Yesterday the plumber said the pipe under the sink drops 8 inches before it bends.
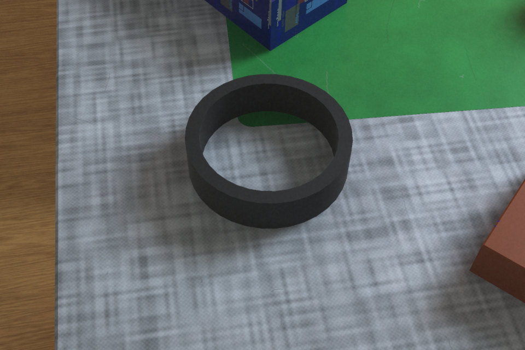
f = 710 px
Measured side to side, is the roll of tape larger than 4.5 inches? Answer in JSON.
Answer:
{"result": false}
